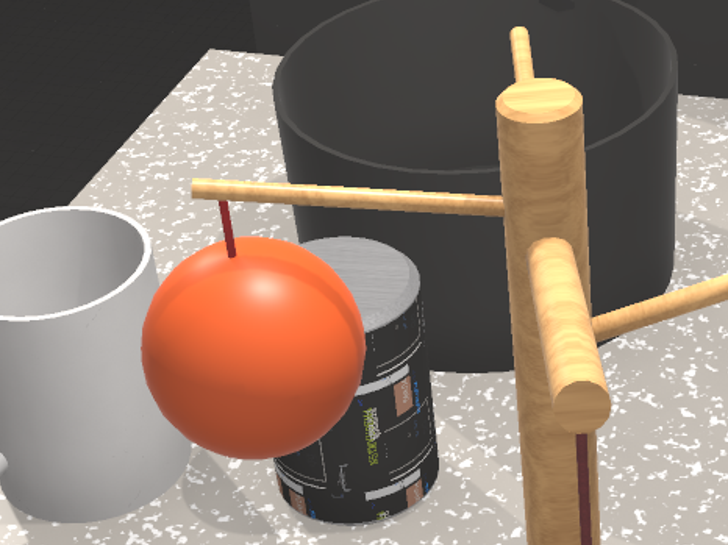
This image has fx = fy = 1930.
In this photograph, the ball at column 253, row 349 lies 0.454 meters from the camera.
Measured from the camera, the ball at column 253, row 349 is 0.454 meters away.
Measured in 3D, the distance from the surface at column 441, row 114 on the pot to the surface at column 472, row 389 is 0.17 meters.
